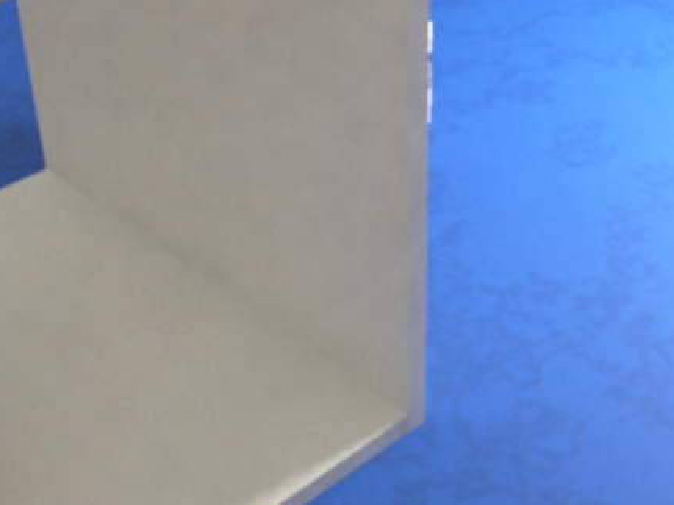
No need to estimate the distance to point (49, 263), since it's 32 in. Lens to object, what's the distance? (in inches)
32
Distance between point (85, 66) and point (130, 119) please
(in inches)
1.7
